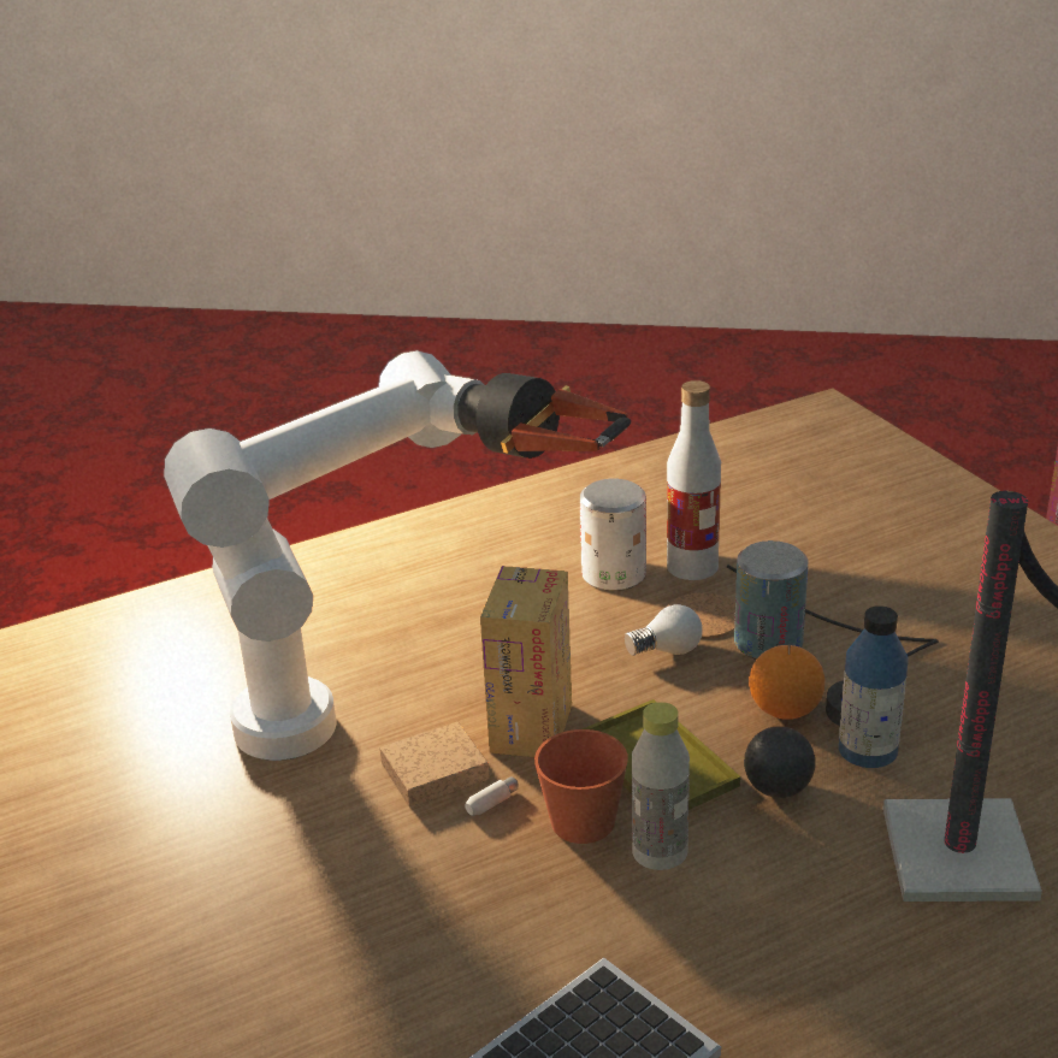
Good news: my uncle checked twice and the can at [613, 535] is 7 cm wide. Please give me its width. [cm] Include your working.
Physical size = 7.0 cm, as given
There's nothing to calculate: the width is 7.0 cm.
